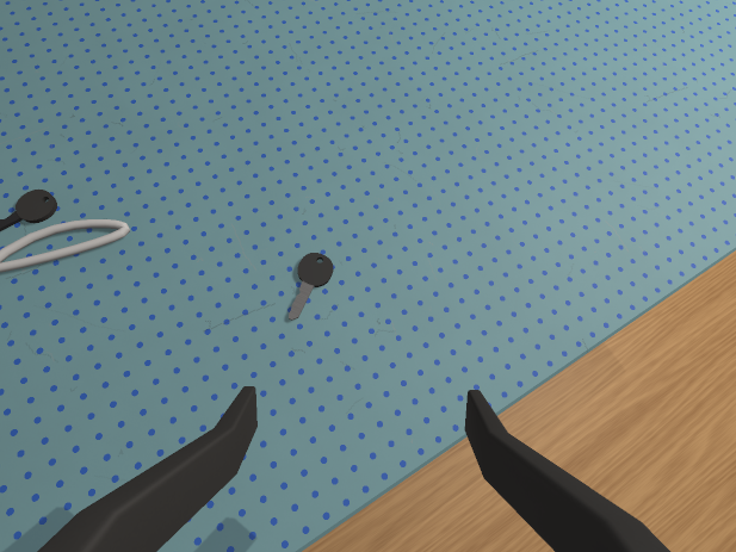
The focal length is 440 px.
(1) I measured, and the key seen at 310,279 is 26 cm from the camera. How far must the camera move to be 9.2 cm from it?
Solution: That would be 16.8 cm.
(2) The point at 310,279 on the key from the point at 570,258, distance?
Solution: 16.9 cm
